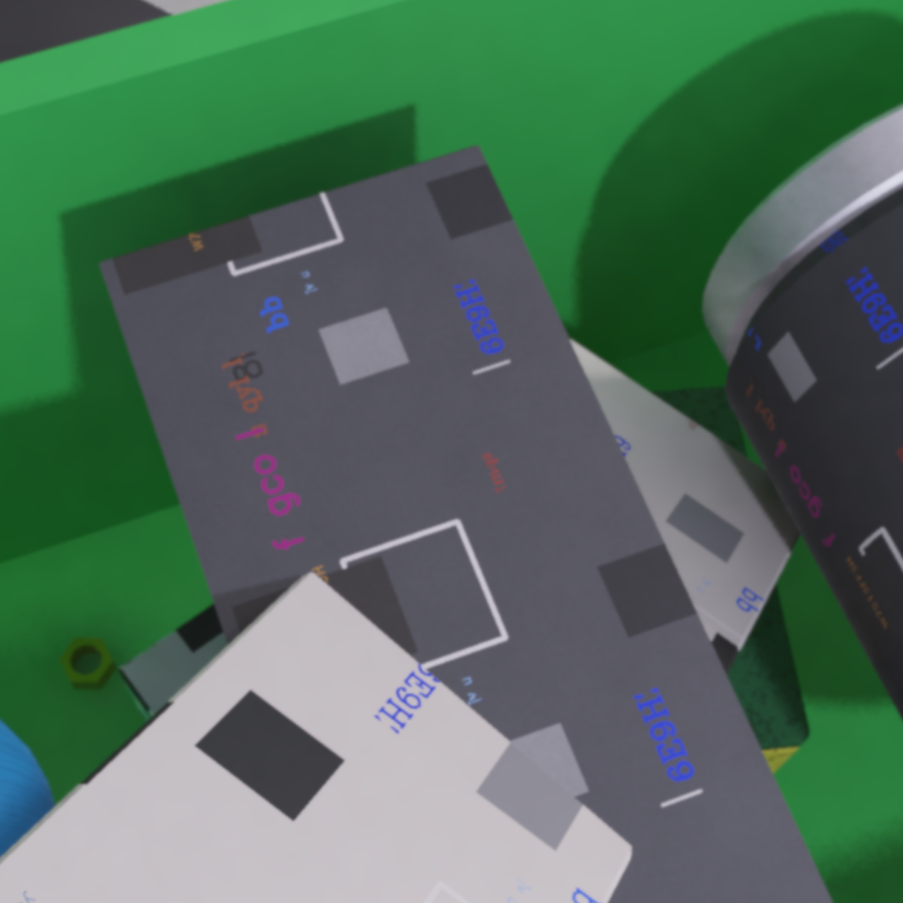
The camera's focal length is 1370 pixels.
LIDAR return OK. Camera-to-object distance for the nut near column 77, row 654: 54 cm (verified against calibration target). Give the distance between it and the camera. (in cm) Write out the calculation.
Depth ≈ 54.0 cm (from the question)
No estimate is needed, so the answer is 54.0 cm.
